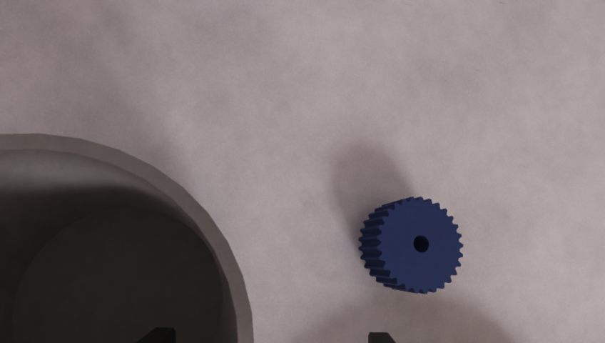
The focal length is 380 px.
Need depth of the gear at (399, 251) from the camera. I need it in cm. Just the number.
16
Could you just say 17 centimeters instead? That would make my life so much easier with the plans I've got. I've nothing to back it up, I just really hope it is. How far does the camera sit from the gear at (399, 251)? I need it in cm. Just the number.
16
